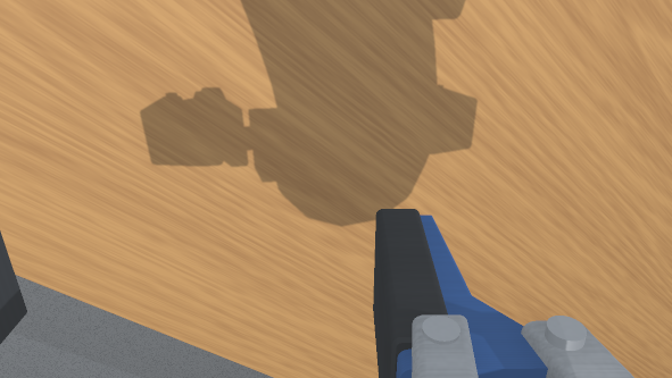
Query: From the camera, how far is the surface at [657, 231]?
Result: 346 mm.
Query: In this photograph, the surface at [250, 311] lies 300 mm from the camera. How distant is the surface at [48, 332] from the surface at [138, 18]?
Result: 1293 mm.
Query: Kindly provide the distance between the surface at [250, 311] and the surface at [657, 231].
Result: 264 mm.
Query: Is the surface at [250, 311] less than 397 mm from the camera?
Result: Yes.
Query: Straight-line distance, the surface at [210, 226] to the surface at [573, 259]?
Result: 228 mm.
